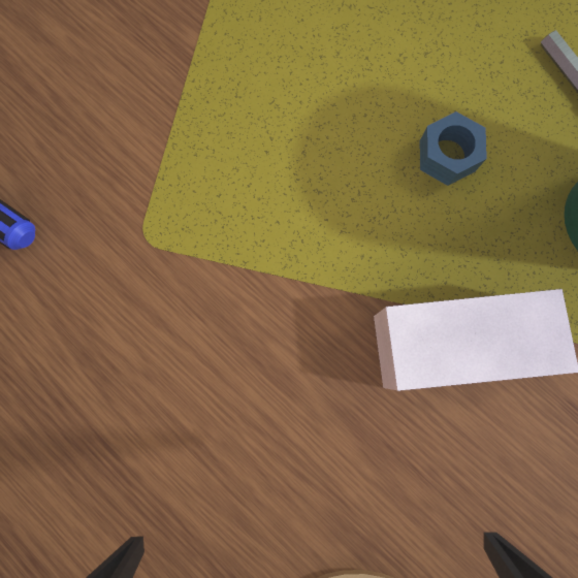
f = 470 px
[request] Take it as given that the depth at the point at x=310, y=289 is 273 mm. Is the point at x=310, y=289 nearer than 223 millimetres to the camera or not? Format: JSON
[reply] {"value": false}
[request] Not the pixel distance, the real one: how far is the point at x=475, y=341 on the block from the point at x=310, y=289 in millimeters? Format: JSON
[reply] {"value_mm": 94}
